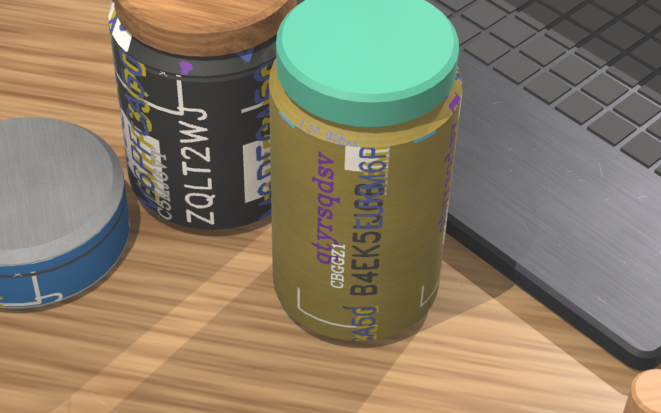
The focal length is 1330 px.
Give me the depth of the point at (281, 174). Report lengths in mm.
484 millimeters
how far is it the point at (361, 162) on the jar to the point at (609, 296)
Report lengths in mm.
140 millimeters
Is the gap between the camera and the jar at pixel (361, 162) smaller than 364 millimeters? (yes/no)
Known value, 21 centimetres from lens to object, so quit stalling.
Yes
